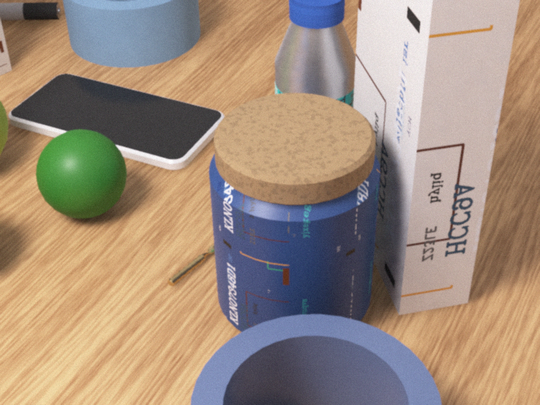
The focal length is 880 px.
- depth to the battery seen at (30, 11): 29 in
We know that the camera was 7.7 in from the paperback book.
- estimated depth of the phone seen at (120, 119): 24 in
